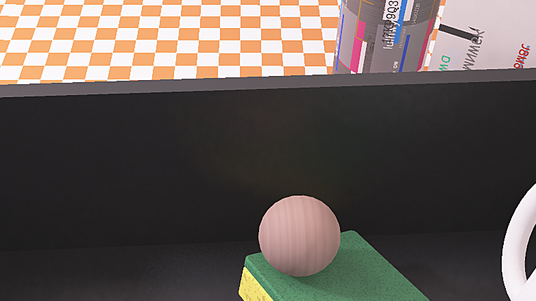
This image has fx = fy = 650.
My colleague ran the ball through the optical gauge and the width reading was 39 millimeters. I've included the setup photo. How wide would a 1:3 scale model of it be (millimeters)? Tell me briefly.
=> Going by the figure you gave, it's 13 millimeters.
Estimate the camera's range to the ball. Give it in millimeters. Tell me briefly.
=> Depth: 299 millimeters.
